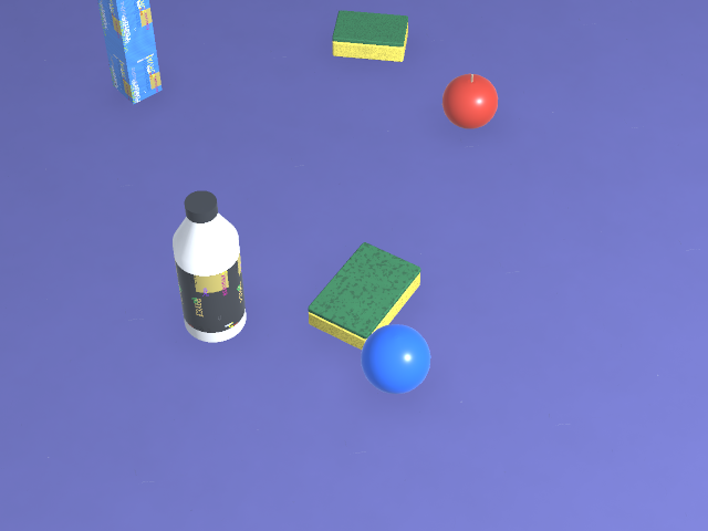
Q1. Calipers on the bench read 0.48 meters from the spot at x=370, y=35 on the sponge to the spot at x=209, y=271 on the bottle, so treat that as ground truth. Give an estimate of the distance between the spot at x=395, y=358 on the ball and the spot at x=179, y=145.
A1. roughly 0.43 meters

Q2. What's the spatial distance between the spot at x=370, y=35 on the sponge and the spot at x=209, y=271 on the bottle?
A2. 0.48 meters

